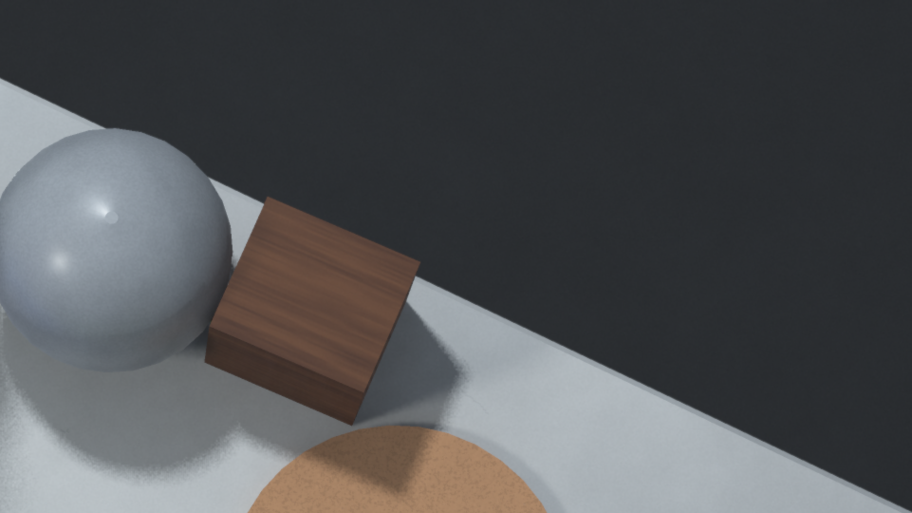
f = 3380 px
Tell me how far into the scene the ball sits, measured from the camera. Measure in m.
0.89 m
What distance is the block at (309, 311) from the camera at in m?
0.914 m
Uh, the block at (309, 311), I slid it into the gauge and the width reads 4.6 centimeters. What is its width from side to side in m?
0.046 m
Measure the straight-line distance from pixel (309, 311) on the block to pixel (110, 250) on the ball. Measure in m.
0.06 m
